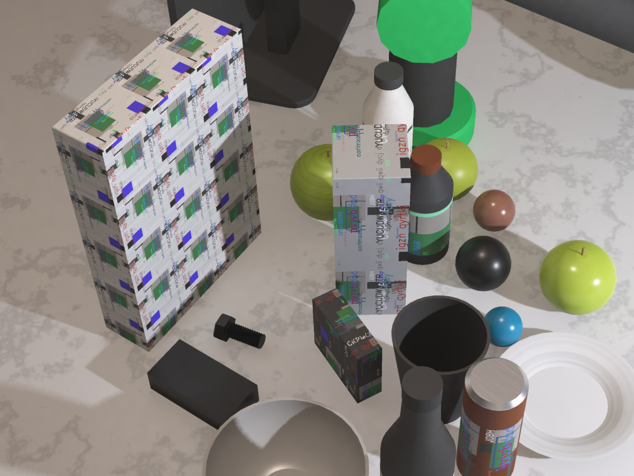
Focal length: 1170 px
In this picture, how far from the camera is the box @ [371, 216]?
Looks like 108 centimeters.
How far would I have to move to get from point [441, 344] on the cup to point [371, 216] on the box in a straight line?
It's about 14 centimeters.
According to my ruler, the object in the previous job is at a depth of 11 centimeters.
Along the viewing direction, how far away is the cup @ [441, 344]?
Roughly 112 centimeters from the viewpoint.
